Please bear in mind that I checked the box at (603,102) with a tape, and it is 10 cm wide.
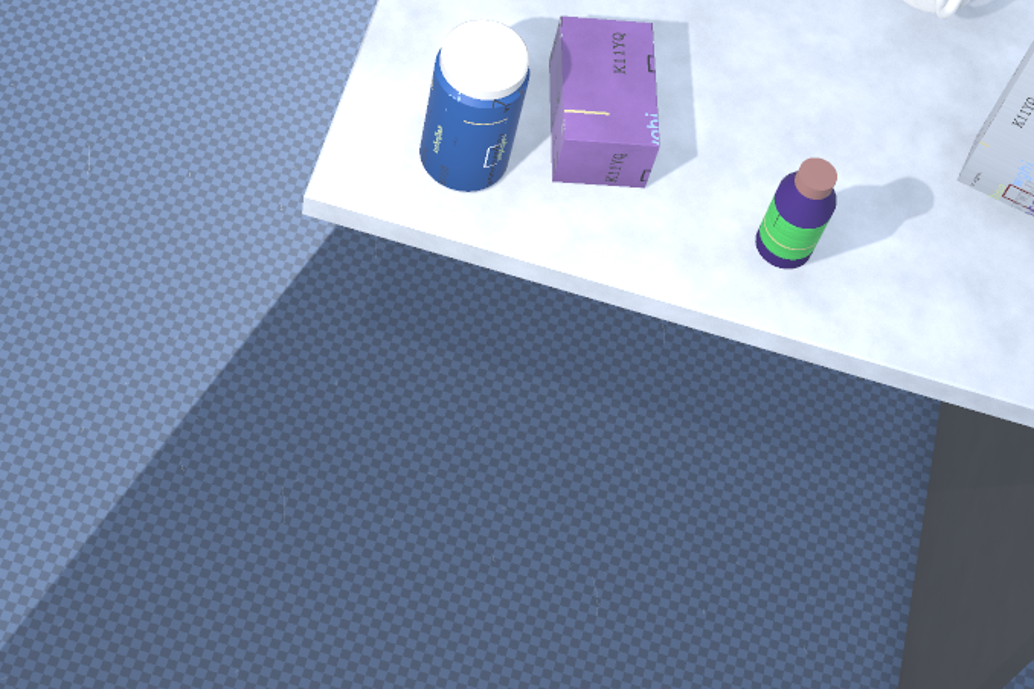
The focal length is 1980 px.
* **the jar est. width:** 8 cm.
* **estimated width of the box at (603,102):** 10 cm.
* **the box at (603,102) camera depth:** 185 cm.
